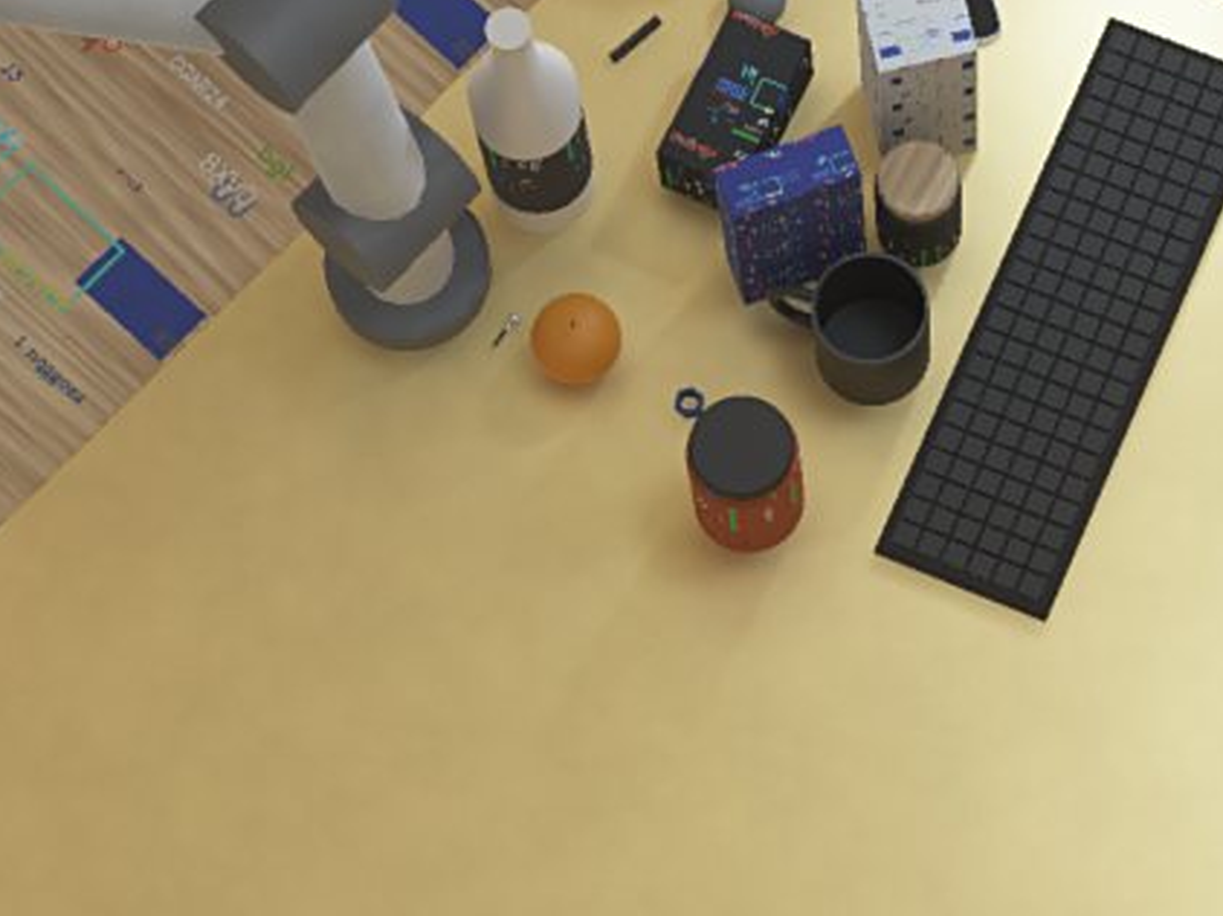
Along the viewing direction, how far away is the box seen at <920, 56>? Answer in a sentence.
The box seen at <920, 56> is at a depth of 3.71 meters.
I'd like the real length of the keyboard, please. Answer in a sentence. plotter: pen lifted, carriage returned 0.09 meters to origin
The span of the keyboard along its longest direction is 0.43 meters.
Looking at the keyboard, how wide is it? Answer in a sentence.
The true width of the keyboard is 0.13 meters.
